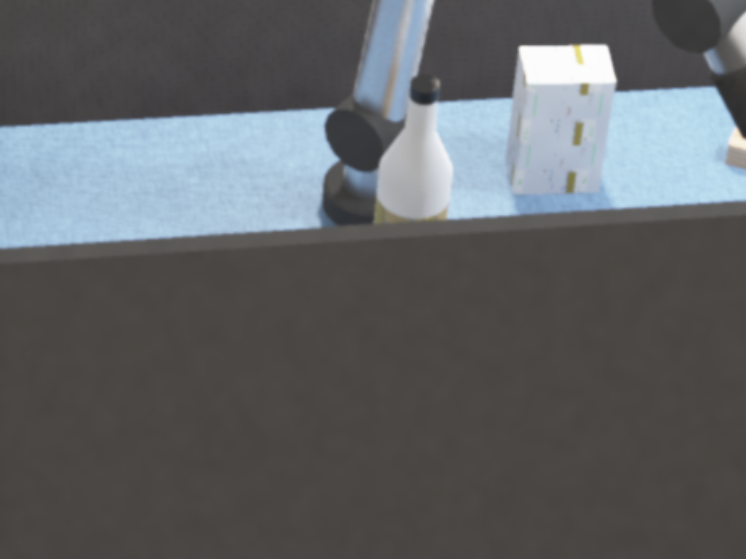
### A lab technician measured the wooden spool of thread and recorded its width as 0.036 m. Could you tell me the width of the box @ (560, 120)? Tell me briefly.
I'd put it at 0.11 m.

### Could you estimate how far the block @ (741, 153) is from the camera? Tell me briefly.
I'd say 4.27 m.

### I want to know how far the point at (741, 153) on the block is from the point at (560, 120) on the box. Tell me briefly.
About 0.24 m apart.

